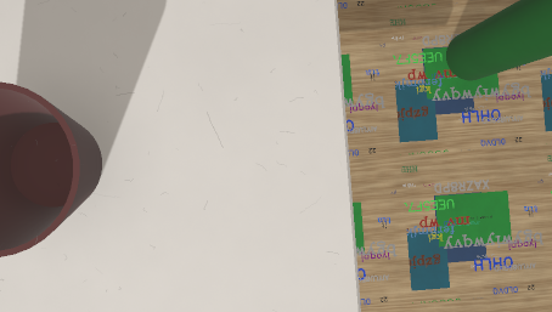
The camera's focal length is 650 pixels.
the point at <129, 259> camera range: 40.1 centimetres
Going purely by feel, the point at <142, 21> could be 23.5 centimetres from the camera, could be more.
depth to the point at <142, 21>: 40 centimetres
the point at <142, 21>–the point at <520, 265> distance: 99.6 centimetres
